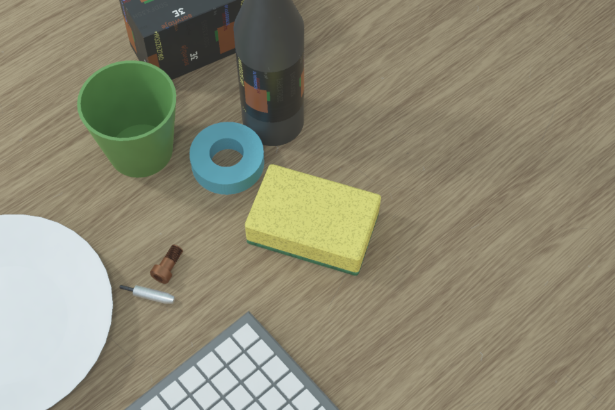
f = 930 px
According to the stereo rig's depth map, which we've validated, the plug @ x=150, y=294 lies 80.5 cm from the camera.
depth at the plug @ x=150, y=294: 80.5 cm.
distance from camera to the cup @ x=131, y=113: 88.5 cm.
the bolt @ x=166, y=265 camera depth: 81.3 cm.
